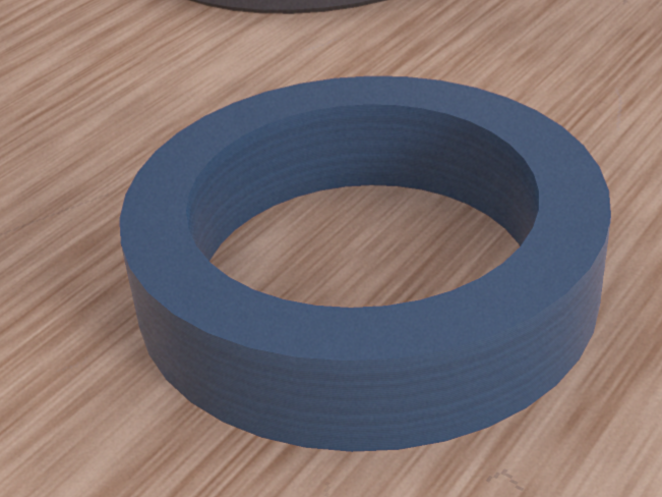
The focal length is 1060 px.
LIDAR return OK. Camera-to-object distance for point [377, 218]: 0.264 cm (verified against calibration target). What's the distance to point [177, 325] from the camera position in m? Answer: 0.204 metres.
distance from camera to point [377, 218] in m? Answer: About 0.264 metres, going by the photo. Is 0.264 cm a typo?
